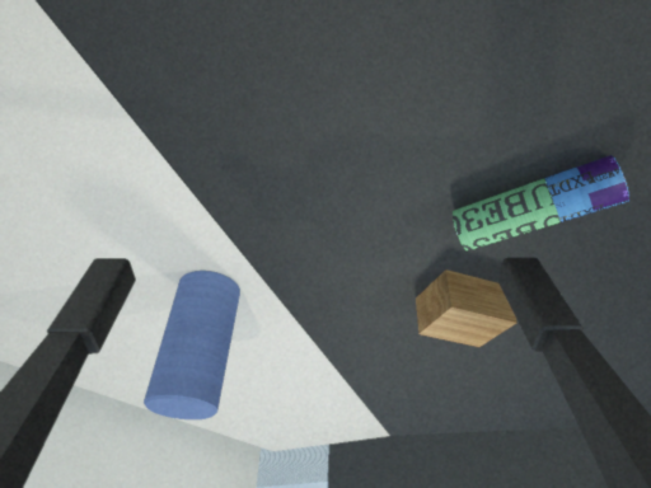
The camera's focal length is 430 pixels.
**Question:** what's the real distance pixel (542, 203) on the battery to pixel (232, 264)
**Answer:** 6.9 inches.

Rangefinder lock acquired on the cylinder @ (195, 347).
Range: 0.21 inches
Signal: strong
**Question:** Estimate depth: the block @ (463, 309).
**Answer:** 9.8 inches.

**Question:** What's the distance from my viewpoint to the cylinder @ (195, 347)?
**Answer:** Roughly 9.5 inches. The 0.21 inches figure must have the wrong number or unit.

